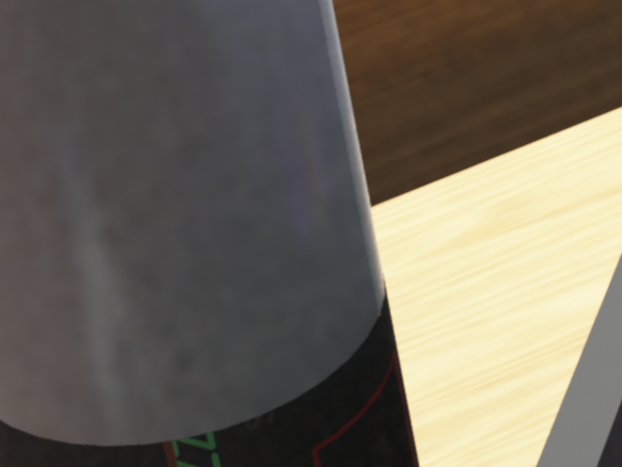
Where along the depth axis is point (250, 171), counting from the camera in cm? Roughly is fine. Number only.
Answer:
52
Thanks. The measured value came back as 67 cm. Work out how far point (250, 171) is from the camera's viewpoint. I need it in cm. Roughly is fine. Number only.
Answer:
67
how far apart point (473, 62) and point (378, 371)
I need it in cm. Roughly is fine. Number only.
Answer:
53
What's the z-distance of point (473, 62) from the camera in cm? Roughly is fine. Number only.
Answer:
125
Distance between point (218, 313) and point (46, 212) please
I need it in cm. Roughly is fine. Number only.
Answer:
5
